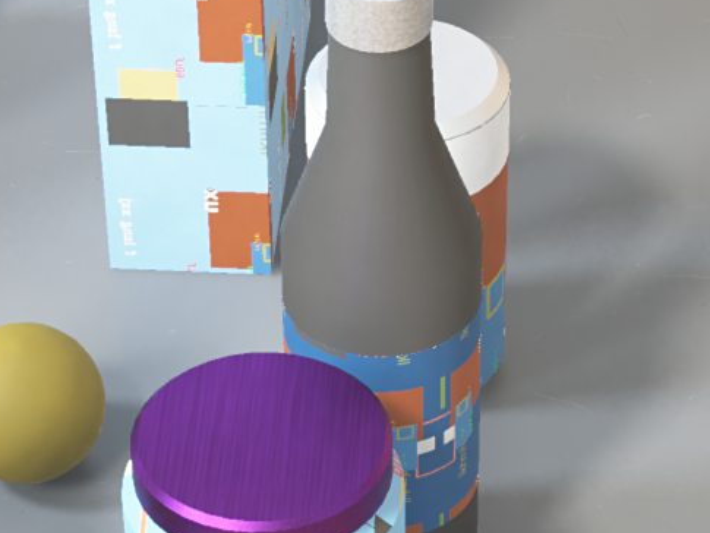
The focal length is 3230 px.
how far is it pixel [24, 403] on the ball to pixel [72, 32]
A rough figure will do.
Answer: 27 cm
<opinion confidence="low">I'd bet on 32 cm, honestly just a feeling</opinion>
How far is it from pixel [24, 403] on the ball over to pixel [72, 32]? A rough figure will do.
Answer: 27 cm
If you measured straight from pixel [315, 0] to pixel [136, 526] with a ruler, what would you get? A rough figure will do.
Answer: 42 cm
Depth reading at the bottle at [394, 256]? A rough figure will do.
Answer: 93 cm
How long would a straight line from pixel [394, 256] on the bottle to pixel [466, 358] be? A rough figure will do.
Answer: 5 cm
